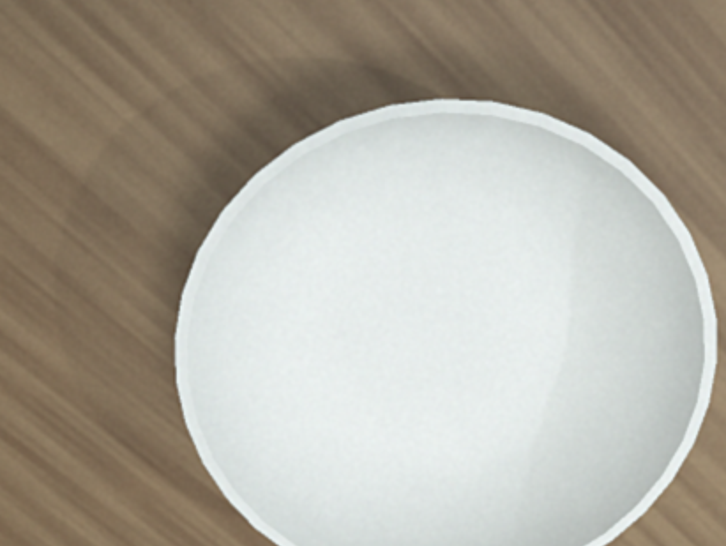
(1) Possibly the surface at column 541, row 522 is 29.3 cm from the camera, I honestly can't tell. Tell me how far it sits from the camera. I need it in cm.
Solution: 27.1
